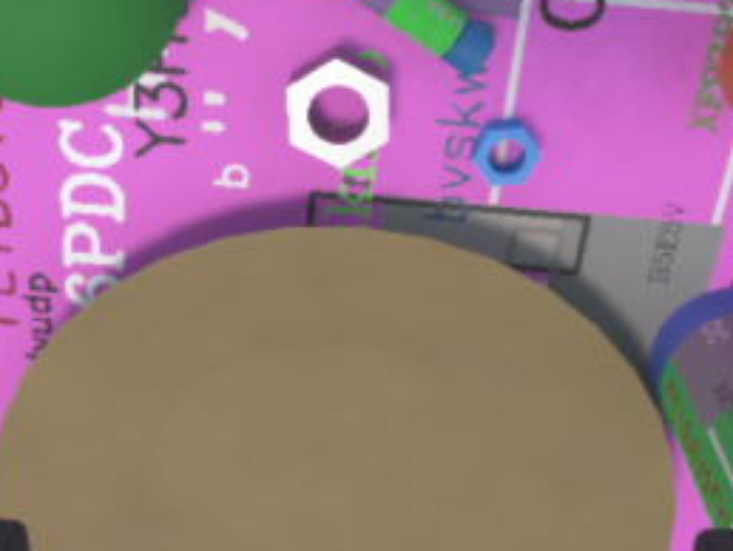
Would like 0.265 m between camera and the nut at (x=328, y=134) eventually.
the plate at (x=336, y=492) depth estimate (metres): 0.36
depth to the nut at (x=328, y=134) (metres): 0.3
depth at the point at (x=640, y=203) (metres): 0.317
